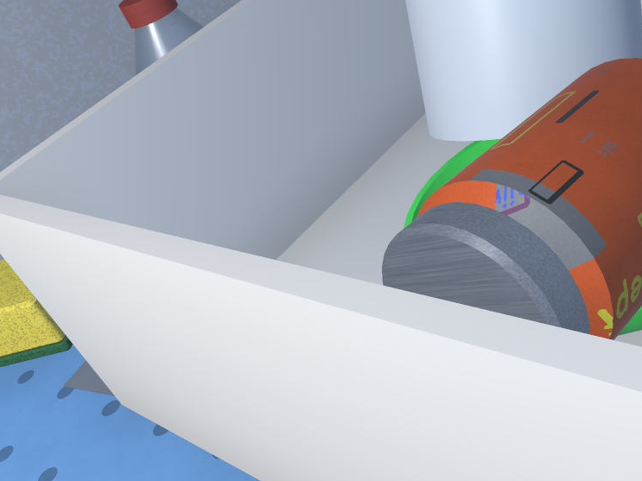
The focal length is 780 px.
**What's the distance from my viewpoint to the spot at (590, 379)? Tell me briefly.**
Looks like 119 mm.

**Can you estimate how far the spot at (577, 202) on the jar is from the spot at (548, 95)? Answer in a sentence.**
My estimate is 103 mm.

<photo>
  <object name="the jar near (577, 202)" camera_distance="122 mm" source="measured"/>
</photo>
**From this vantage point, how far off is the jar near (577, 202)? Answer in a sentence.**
The camera is 122 mm from the jar near (577, 202).

